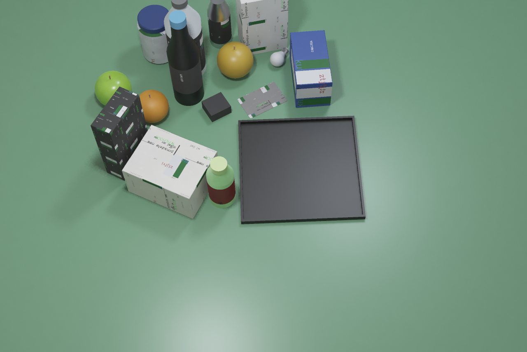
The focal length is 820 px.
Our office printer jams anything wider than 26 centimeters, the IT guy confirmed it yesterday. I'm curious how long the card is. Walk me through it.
Depth ≈ 162.9 cm
Opposite edges: (243, 109), (280, 91)
Span in the image = √((280 - 243)² + (109 - 91)²) = 41 px
Real span = depth × span in the image / focal length = 162.9 × 41 / 820 = 8.1 cm
